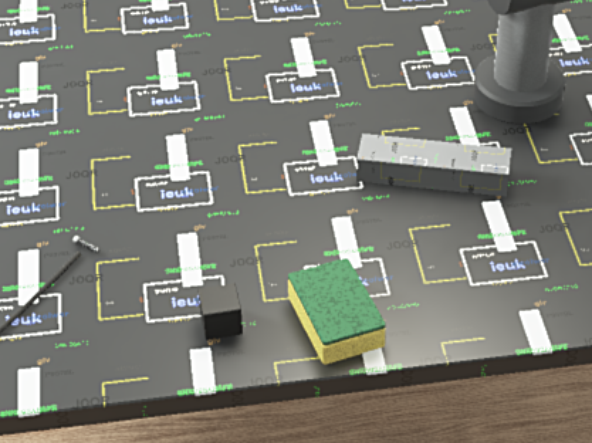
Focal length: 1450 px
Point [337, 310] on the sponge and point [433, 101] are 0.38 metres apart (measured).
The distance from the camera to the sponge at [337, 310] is 1.38 metres.
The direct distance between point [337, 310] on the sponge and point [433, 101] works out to 0.38 metres.
